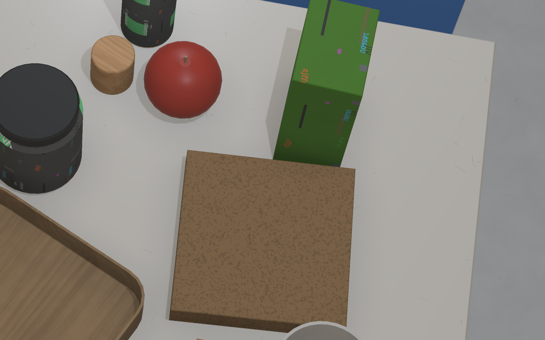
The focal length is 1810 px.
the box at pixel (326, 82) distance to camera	1.6 m
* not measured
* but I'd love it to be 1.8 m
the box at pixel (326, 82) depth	1.6 m
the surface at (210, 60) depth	1.7 m
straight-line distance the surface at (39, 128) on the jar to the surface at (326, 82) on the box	0.3 m
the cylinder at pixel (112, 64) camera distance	1.7 m
